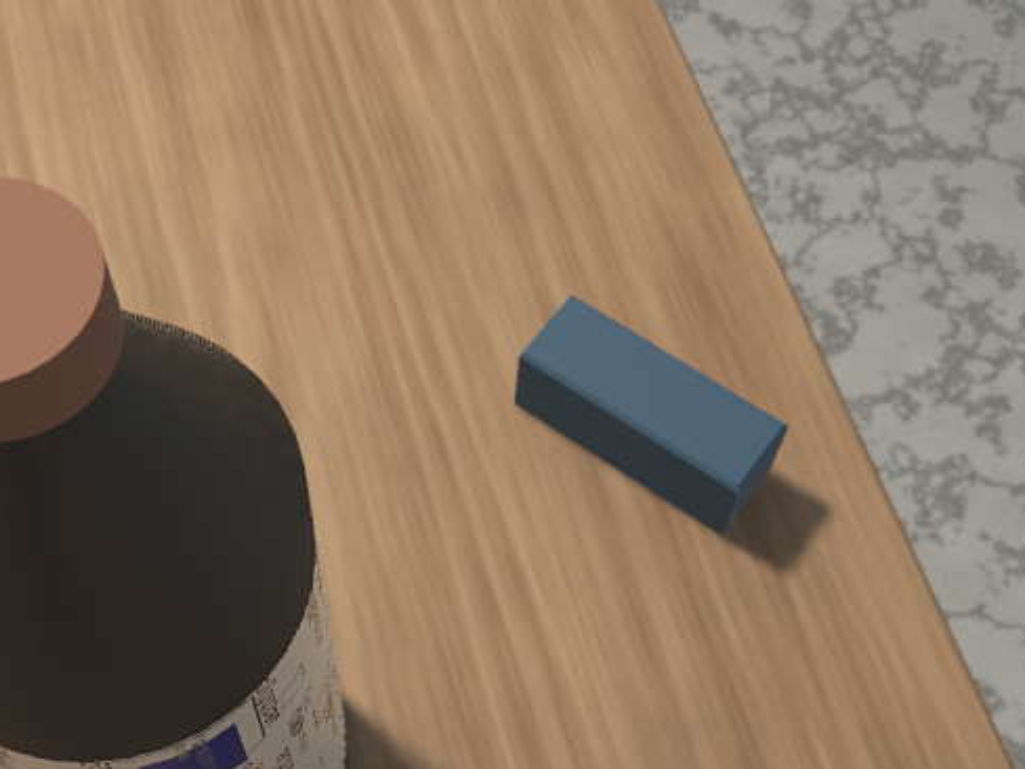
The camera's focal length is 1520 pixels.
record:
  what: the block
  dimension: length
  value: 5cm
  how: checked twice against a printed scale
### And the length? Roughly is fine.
5cm

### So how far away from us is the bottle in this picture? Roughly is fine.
15cm

